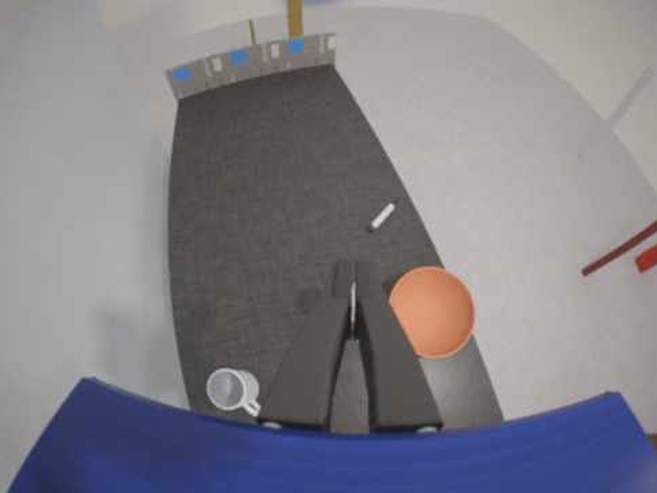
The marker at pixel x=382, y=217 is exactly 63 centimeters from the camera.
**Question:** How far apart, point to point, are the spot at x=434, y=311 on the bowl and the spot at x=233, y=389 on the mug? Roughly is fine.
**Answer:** approximately 43 centimeters

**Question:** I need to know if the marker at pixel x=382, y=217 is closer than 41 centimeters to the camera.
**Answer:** no

